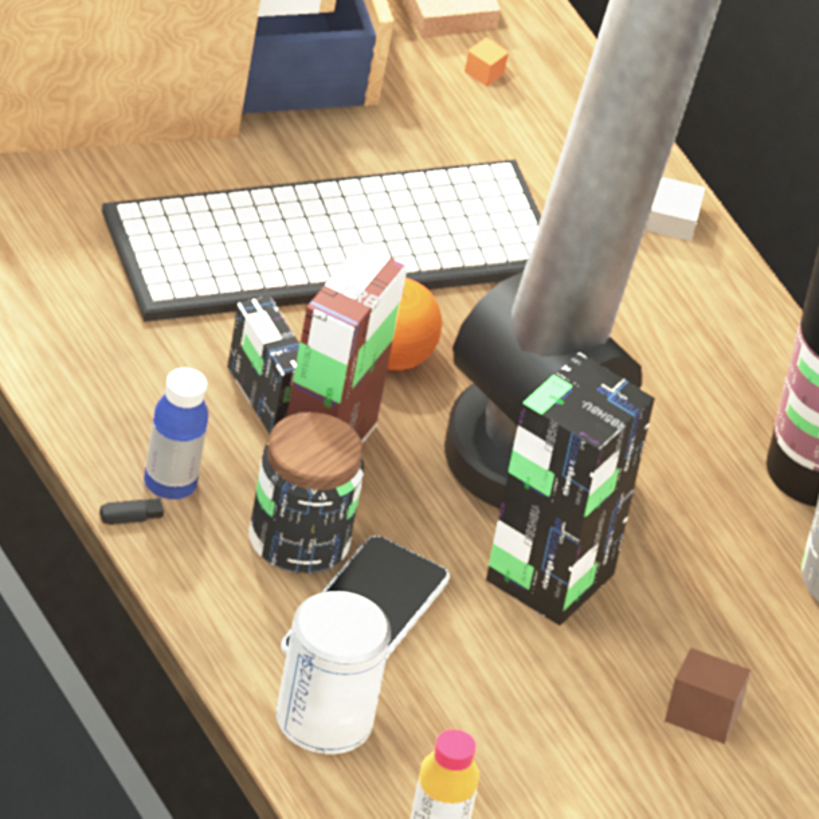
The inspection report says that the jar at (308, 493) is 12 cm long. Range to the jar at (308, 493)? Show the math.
Physical span = 12.0 cm (your figure)
Opposite edges: (292, 571), (322, 414)
Apparent span = √((322 - 292)² + (571 - 414)²) = 160 px
Focal length ≈ 6910 px
Depth = focal length · physical span / apparent span = 6910 · 12.0 / 160 = 518.2 cm
